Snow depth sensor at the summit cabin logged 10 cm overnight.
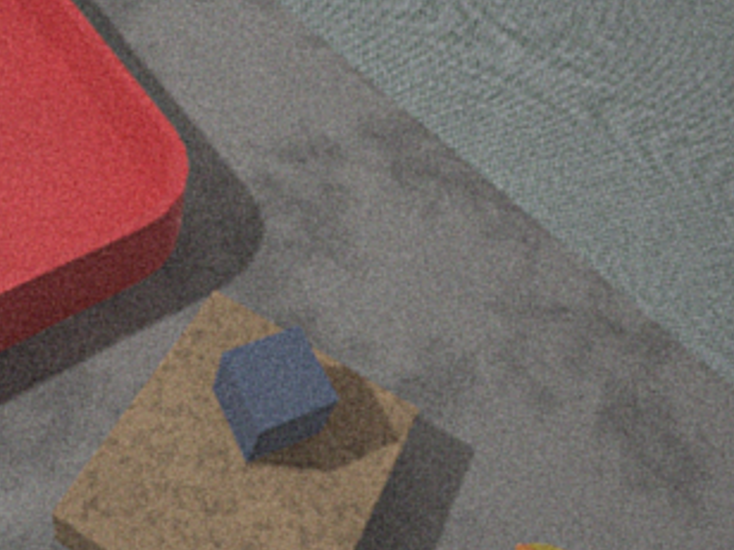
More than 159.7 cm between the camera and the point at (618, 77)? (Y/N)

Y.

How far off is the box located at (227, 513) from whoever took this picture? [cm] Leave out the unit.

30.2

